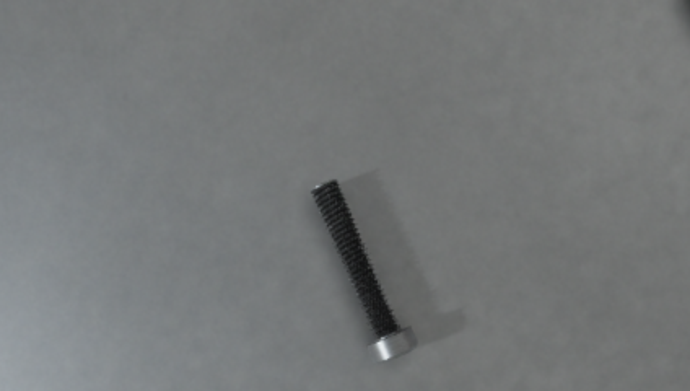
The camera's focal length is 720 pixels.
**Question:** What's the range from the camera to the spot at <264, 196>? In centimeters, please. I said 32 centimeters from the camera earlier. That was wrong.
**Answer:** about 28.9 cm

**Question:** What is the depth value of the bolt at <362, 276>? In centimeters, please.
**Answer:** about 27.1 cm

